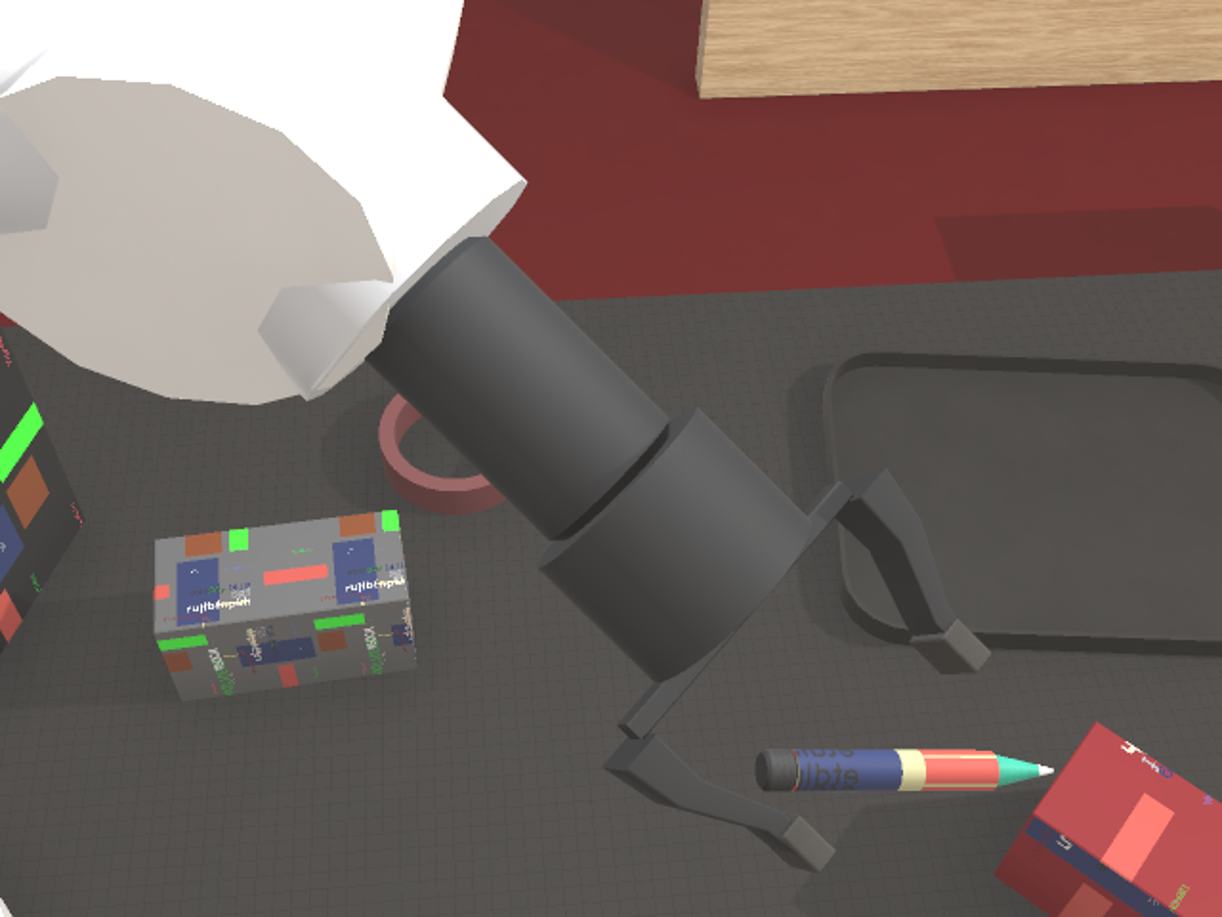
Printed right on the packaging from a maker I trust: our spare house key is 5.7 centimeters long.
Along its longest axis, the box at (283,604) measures 12.9 centimeters.
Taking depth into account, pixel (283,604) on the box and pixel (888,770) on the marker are 43.3 centimeters apart.
